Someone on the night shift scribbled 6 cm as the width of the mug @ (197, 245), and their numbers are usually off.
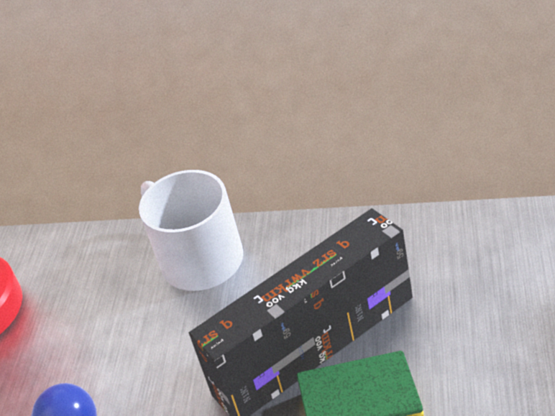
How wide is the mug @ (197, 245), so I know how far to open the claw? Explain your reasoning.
Depth ≈ 89.2 cm
Endpoints: (150, 242), (233, 218)
Span in the image = sqrt((233 - 150)^2 + (242 - 218)^2) = 86 px
Focal length ≈ 930 px
Actual span = depth * span in the image / focal length = 89.2 * 86 / 930 = 8.2 cm
